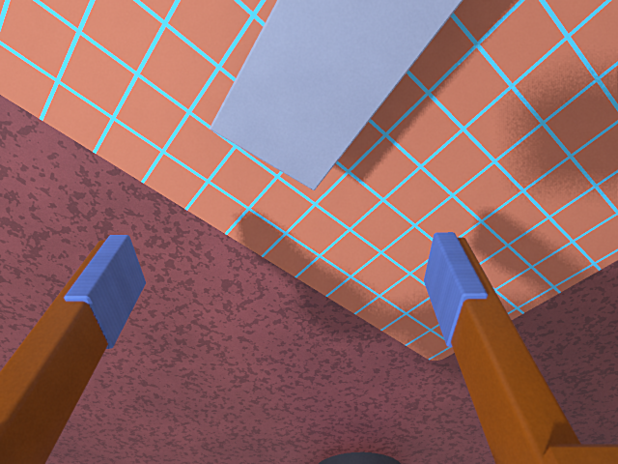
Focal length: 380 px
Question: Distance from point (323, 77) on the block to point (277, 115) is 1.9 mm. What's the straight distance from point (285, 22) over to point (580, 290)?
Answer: 22.4 cm

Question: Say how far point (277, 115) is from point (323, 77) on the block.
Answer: About 1.9 cm, going by the photo. Is 1.9 mm a typo?

